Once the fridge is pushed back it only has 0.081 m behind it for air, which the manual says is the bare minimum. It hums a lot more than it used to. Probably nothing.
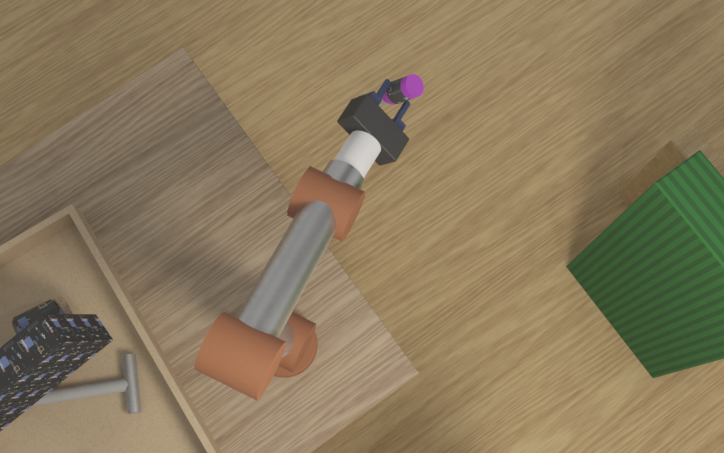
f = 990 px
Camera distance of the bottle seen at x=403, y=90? Roughly 1.79 m
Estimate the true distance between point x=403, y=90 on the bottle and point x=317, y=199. Roughly 0.28 m
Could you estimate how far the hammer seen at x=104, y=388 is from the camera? Roughly 1.87 m
